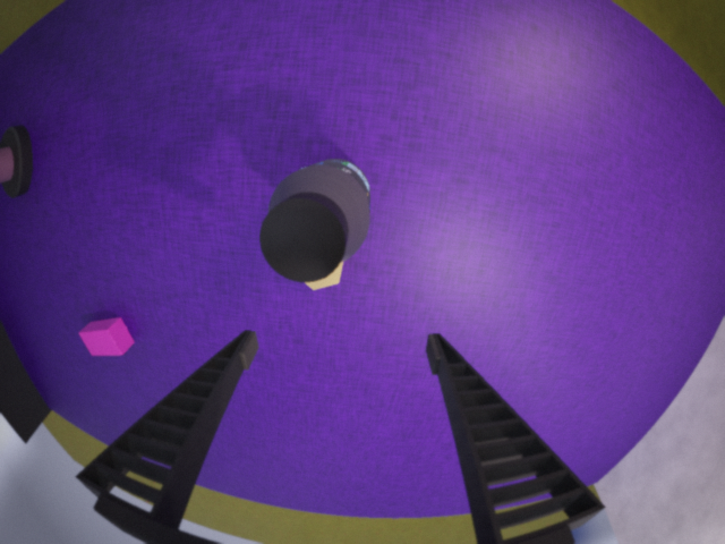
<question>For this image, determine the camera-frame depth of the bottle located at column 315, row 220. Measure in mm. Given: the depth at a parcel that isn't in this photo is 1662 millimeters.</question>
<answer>93 millimeters</answer>
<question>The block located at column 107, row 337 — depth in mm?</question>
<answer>225 millimeters</answer>
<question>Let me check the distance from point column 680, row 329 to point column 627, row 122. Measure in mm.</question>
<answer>324 millimeters</answer>
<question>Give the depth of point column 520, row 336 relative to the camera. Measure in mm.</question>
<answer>236 millimeters</answer>
